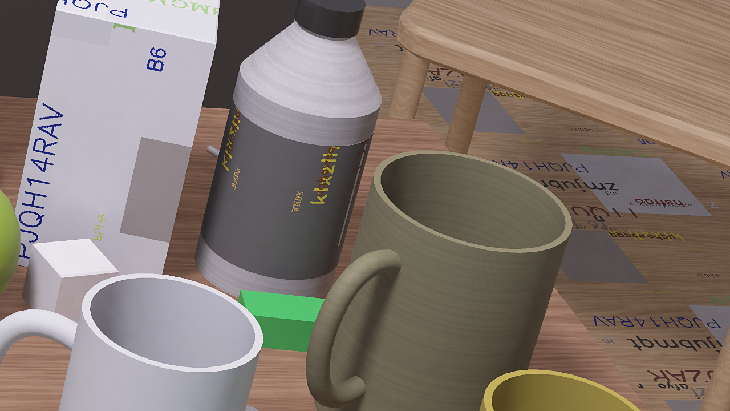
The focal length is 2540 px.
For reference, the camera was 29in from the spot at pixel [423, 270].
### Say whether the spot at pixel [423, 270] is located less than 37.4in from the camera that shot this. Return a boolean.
true

